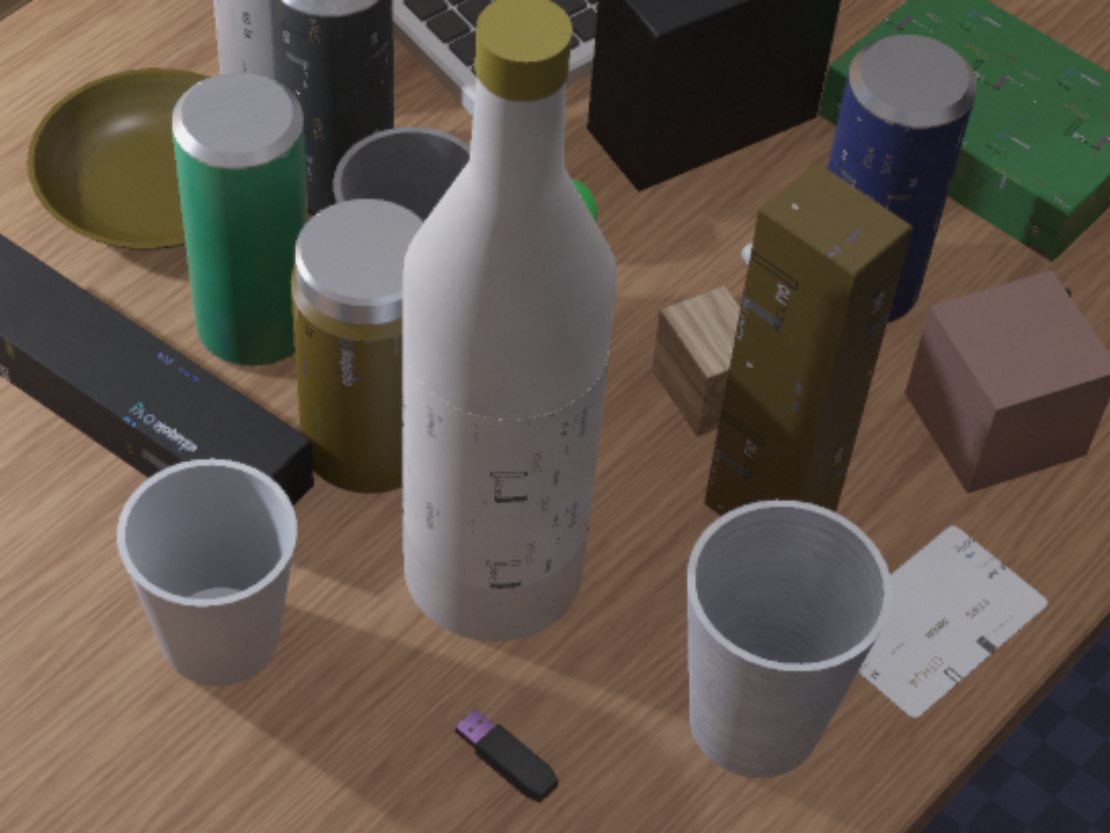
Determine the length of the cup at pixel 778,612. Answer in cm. 11
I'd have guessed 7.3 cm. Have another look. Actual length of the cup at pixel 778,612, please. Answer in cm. 11
